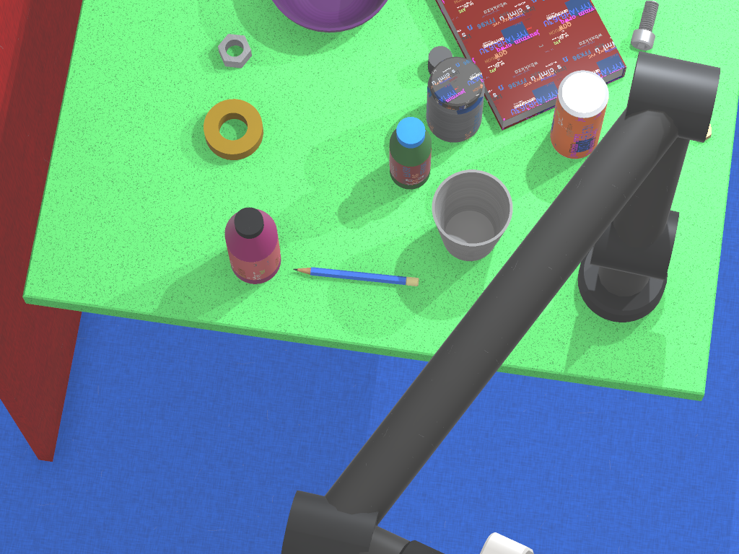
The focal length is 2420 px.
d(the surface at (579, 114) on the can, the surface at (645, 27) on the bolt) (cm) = 20
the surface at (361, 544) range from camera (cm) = 216
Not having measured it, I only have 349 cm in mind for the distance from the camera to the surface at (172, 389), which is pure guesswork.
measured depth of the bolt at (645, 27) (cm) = 266
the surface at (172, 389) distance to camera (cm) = 340
